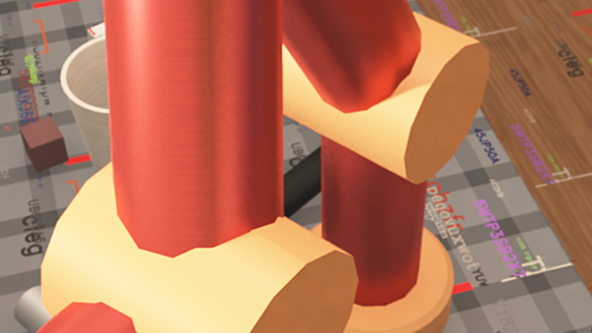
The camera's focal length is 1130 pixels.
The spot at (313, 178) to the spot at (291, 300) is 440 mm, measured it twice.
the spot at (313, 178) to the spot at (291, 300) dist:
440 mm.
